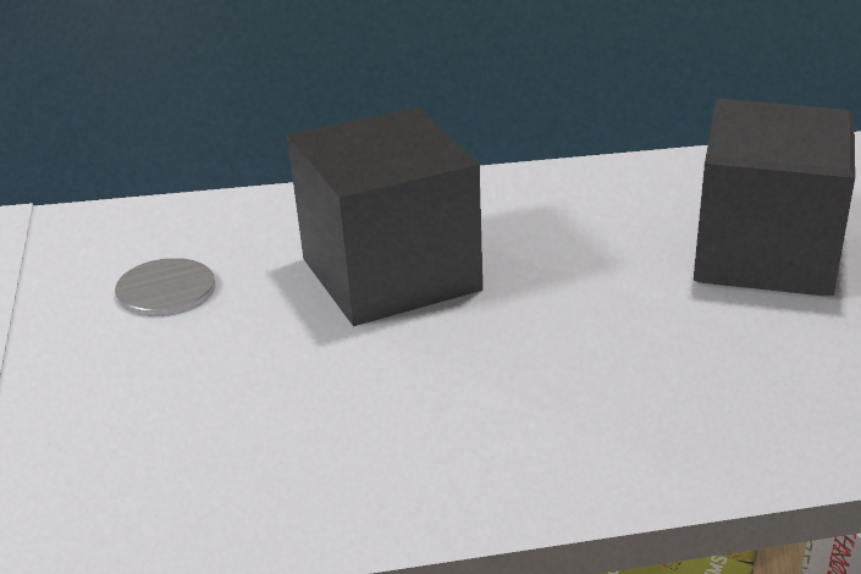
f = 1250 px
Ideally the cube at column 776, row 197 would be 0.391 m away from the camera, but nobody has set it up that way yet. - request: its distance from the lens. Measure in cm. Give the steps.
Real size ≈ 3.4 cm
Edges: (703, 189), (848, 204)
Size in pixels = √((848 - 703)² + (204 - 189)²) = 146 px
Distance = focal length · real size / size in pixels = 1250 · 3.4 / 146 = 29.1 cm
